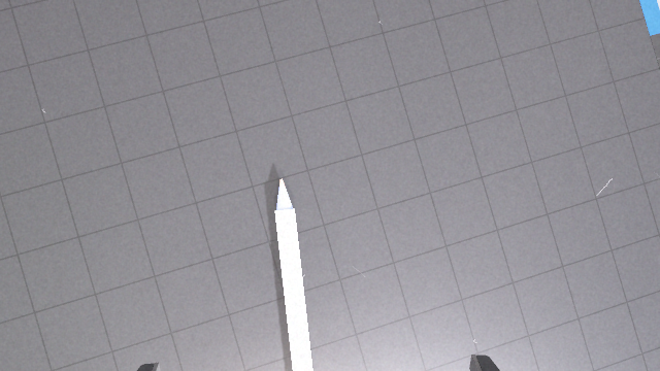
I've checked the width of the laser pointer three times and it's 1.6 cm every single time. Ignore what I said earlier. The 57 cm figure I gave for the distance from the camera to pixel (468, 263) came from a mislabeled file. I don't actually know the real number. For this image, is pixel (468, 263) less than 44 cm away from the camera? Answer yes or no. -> Yes
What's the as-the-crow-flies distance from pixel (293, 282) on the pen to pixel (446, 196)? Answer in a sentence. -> The vector from pixel (293, 282) on the pen to pixel (446, 196) has a length of 10 cm.
